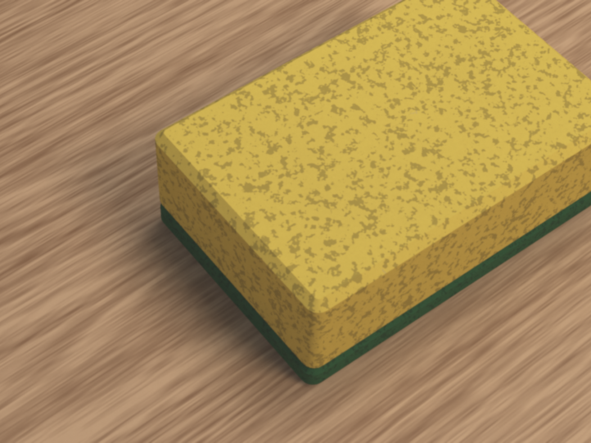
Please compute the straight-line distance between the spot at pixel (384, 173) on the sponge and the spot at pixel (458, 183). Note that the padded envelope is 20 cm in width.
About 1.6 cm
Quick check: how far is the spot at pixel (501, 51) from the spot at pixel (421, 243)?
About 5.9 cm
